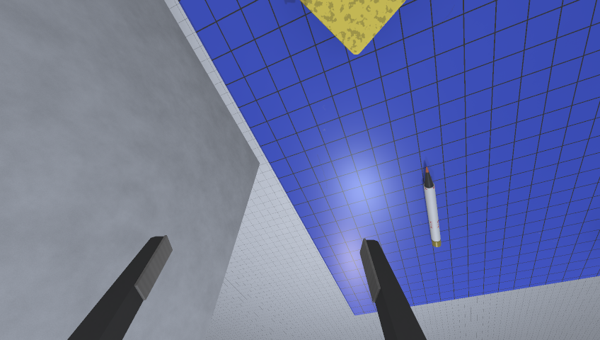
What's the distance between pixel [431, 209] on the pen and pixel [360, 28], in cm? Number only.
17.3

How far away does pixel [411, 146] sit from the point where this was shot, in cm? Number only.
19.3

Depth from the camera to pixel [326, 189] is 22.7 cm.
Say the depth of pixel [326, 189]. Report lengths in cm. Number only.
22.7

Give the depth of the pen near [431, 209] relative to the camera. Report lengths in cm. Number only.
22.6

